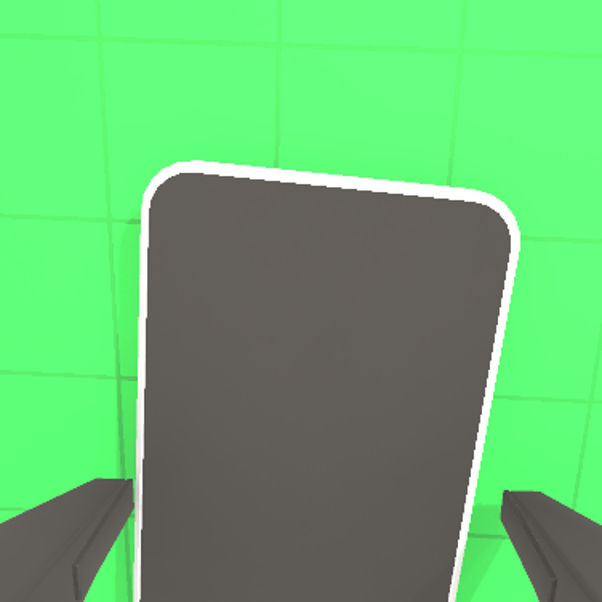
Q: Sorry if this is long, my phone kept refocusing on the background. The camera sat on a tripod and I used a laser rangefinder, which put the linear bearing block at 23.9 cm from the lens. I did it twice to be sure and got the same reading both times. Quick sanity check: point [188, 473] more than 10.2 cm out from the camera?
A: Yes
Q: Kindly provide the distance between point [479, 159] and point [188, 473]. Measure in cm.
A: 8.6
